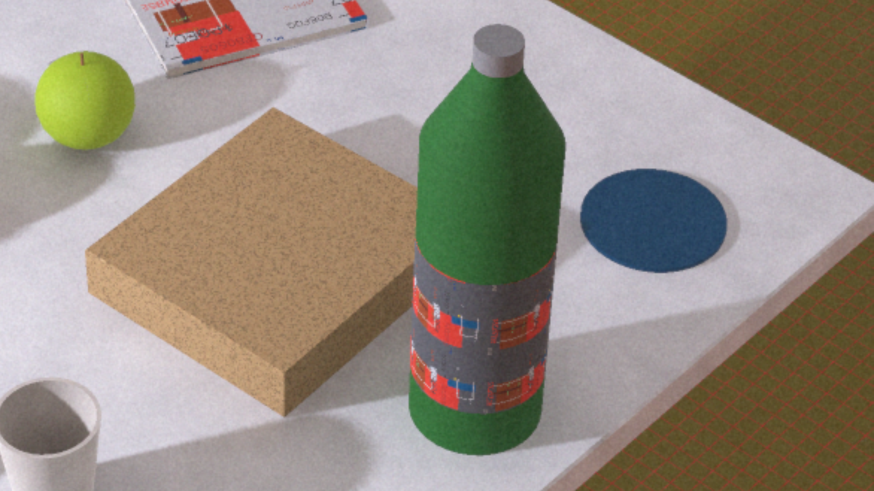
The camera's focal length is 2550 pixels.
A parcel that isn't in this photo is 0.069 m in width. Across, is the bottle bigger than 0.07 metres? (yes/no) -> yes
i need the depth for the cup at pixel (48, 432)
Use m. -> 1.61
